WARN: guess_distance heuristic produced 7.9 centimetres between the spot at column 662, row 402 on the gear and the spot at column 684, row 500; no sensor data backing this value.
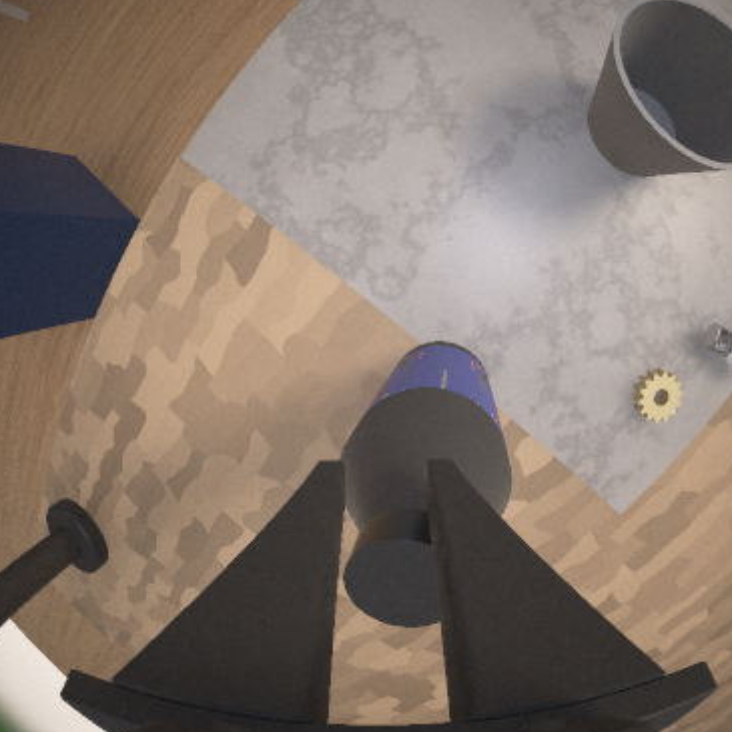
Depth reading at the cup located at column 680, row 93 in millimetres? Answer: 158
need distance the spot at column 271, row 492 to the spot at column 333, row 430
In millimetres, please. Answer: 76
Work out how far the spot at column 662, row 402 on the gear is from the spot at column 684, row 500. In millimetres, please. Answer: 91
